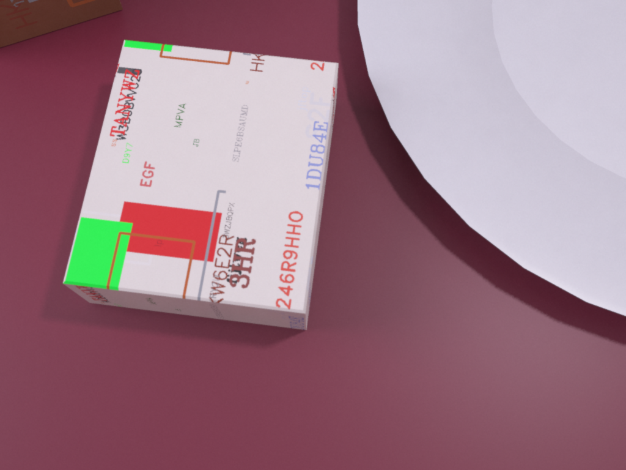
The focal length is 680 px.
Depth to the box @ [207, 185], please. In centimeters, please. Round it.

22

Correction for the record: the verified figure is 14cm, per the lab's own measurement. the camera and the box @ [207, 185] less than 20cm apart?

yes

